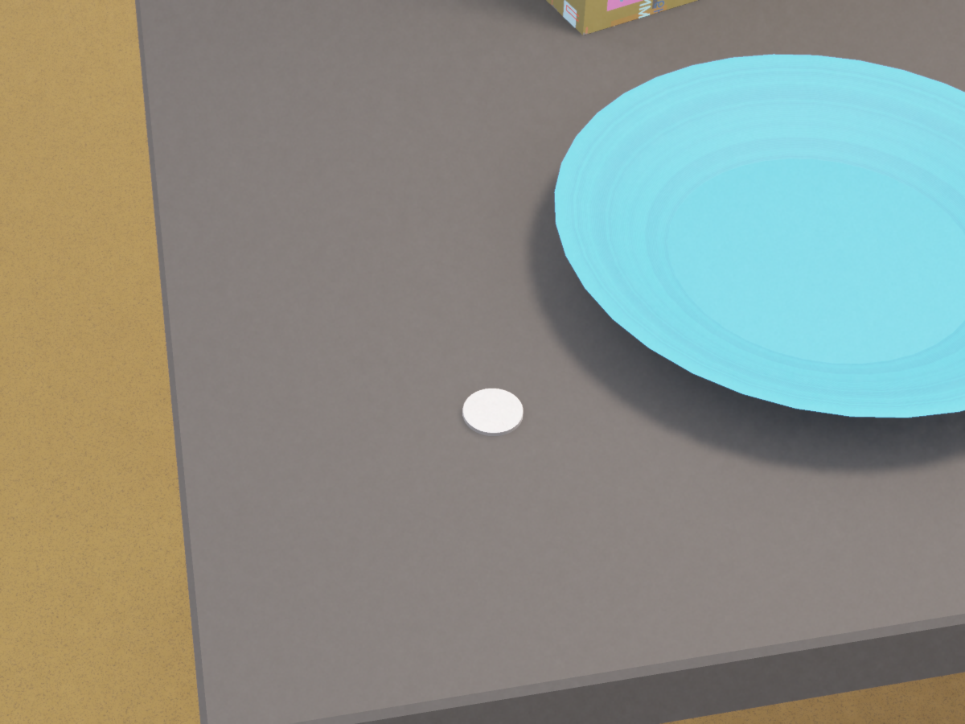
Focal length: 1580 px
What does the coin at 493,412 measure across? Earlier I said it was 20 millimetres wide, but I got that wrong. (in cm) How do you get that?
Depth ≈ 49.1 cm
Edges: (463, 412), (523, 412)
Span in pixels = 523 - 463 = 60 px
True span = depth · span in pixels / focal length = 49.1 · 60 / 1580 = 1.9 cm
